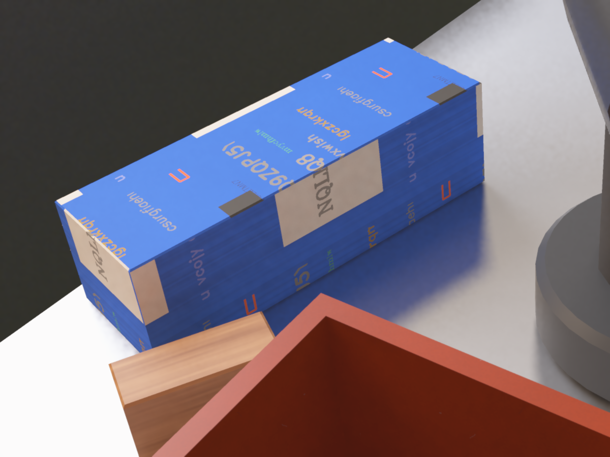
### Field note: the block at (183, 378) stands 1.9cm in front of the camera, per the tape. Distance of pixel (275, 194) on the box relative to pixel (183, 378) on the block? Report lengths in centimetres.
Looks like 9.9cm.

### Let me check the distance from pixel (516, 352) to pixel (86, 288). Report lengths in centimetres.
About 21.3cm apart.

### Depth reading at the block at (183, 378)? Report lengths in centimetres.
About 45cm, going by the photo. Is 1.9cm a typo?

